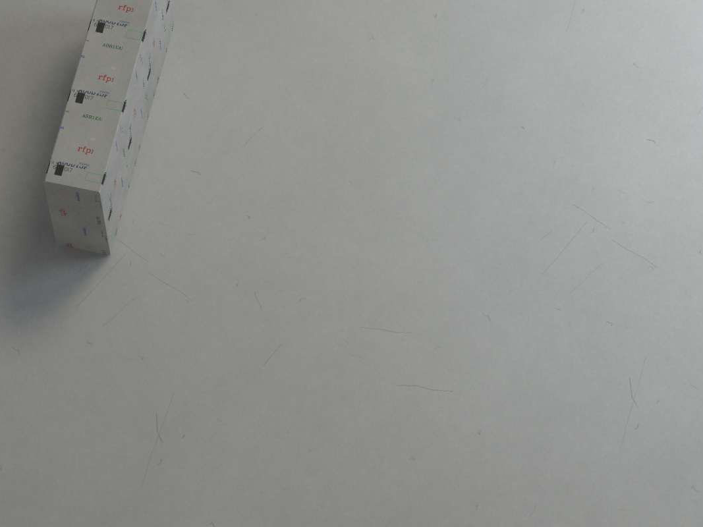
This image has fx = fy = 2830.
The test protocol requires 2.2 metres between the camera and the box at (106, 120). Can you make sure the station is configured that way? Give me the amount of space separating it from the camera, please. Roughly 1.82 metres.
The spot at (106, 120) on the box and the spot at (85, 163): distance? roughly 0.03 metres
